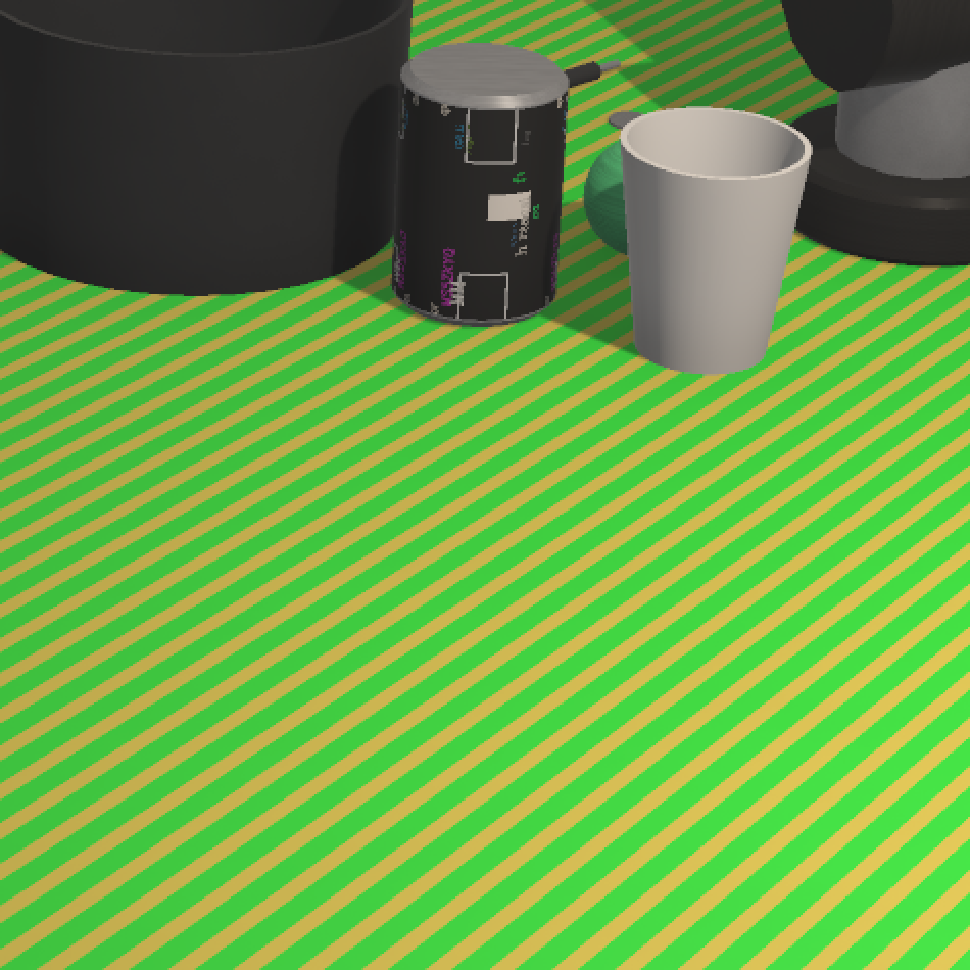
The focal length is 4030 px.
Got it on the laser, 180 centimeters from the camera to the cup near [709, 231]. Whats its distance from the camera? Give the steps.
Distance = 180.0 cm (from the question)
Answer: 180.0 cm
